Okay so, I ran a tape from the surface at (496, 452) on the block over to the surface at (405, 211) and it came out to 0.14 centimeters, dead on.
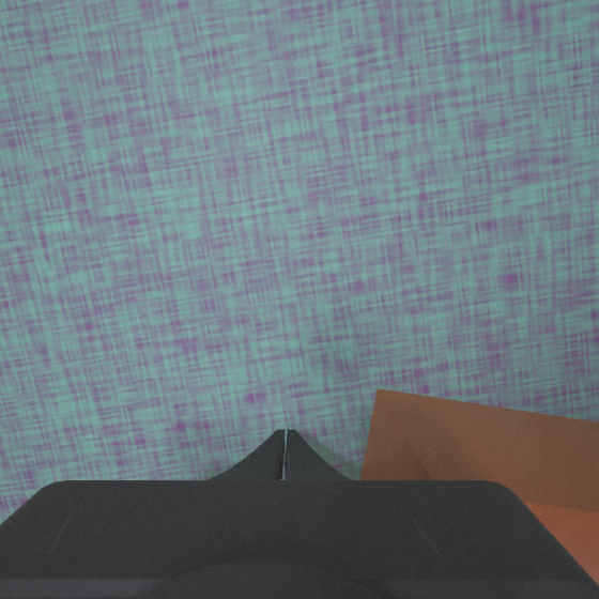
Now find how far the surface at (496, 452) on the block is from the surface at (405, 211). 0.14 centimeters can't be right. It looks like about 11.1 centimeters.
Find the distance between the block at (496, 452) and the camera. about 12.6 centimeters
